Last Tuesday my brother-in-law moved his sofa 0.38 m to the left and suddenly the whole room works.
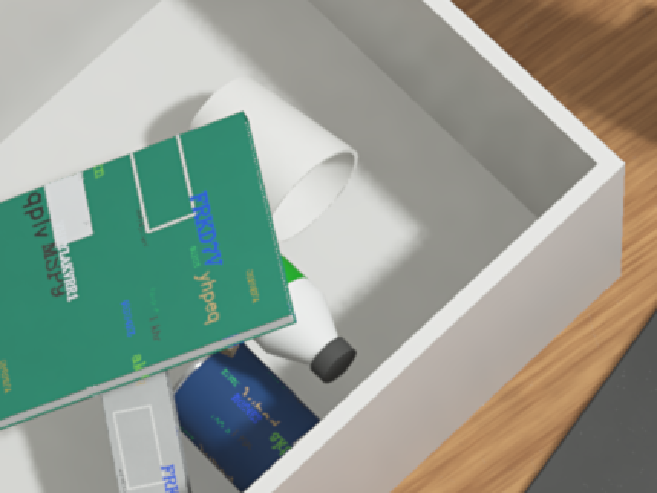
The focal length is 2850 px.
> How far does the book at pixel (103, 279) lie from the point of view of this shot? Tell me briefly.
Estimated at 1.87 m.
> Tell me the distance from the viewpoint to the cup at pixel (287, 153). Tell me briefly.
About 1.96 m from the camera.
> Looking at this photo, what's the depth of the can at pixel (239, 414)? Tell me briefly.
It's about 1.92 m away.
